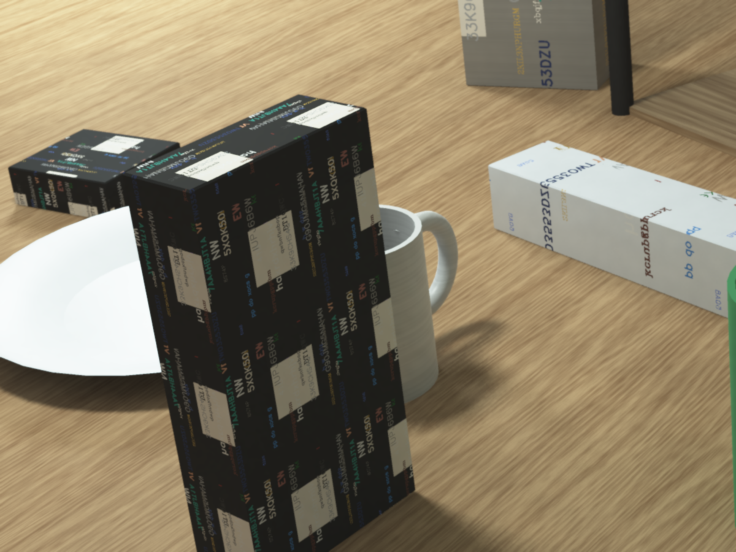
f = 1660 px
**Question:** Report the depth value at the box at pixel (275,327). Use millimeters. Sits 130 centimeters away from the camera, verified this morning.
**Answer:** That's 1300 millimetres.

